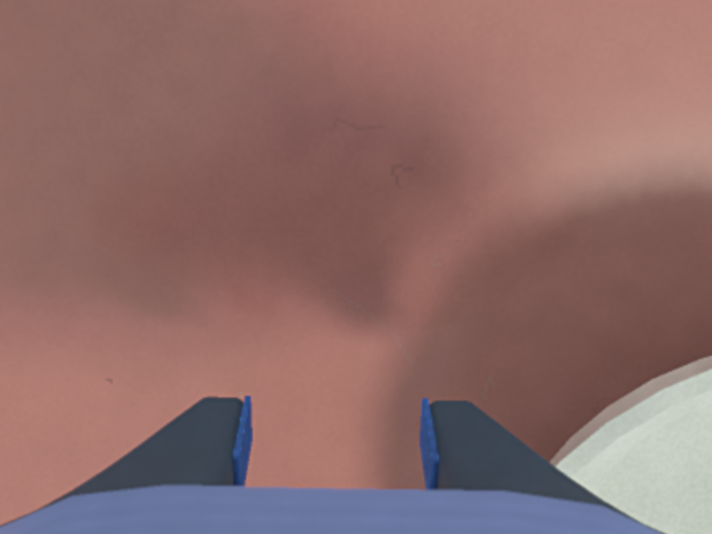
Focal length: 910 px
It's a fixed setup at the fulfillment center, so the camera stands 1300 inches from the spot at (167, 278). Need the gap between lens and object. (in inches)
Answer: That 1300 inches doesn't fit this picture. I'd estimate 6 inches.
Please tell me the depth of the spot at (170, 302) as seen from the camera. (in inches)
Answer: 6 inches.
